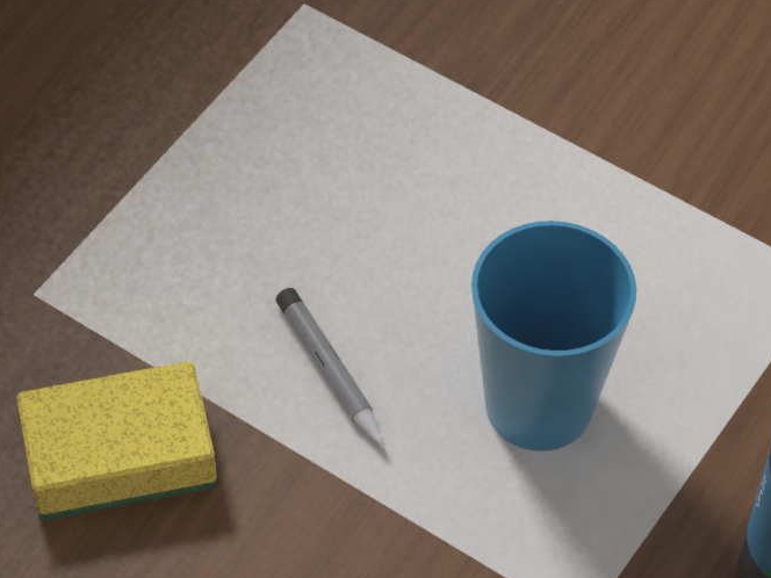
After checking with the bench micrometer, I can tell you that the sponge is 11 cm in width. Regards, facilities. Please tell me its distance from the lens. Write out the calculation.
Actual size = 11.0 cm (given)
Endpoints: (26, 457), (207, 423)
Apparent size = √((207 − 26)² + (457 − 423)²) = 184 px
Focal length ≈ 2340 px
Distance from the camera = focal length × actual size ÷ apparent size = 2340 × 11.0 ÷ 184 = 139.9 cm
